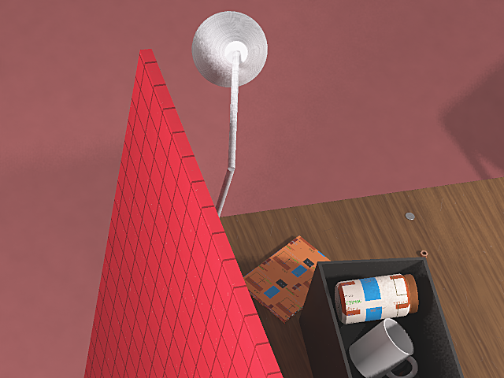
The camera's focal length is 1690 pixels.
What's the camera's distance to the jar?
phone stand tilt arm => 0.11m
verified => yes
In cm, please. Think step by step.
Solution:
Physical span ≈ 7.3 cm
Edge pixels: (373, 277), (379, 319)
Span in pixels = sqrt((379 - 373)^2 + (319 - 277)^2) = 42 px
Distance from the camera = focal length * physical span / span in pixels = 1690 * 7.3 / 42 = 293.7 cm
